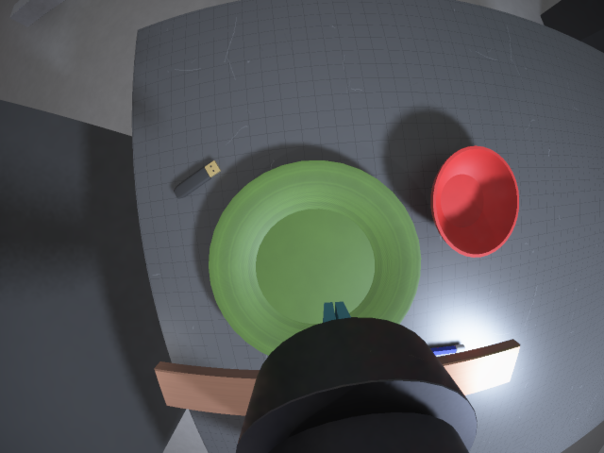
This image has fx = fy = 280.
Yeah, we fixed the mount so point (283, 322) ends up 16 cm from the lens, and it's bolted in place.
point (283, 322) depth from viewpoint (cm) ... 16
